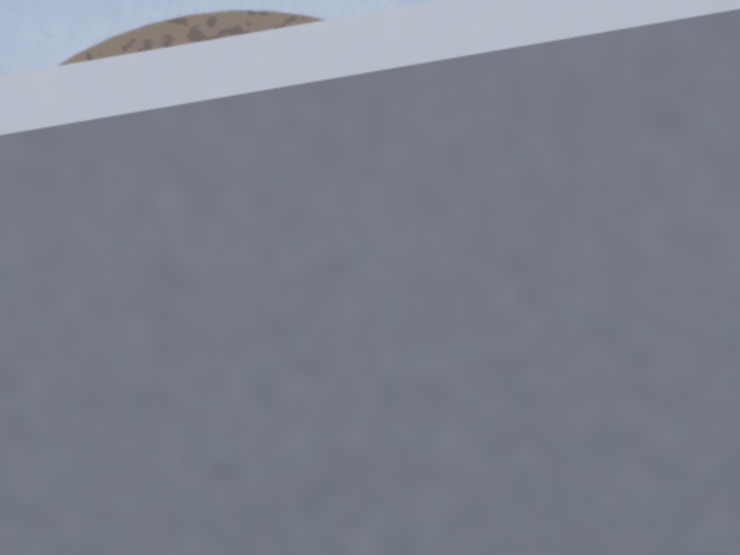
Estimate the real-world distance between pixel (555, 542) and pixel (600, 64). 73 millimetres.
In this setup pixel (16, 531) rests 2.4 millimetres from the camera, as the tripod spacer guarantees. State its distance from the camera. Roughly 417 millimetres. The 2.4 millimetres figure must have the wrong number or unit.
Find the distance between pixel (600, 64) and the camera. 375 millimetres.
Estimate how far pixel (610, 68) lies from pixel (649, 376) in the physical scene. 46 millimetres.
